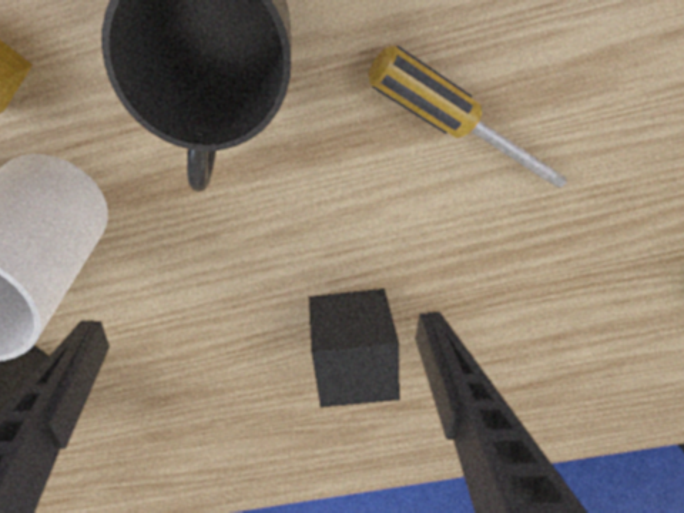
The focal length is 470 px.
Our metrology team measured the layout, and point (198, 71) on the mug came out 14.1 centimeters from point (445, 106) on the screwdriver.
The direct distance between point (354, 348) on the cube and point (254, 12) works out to 21.4 centimeters.
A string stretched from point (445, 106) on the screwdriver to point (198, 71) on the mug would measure 14.1 centimeters.
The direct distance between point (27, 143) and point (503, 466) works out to 31.5 centimeters.
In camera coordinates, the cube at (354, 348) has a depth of 32.1 centimeters.
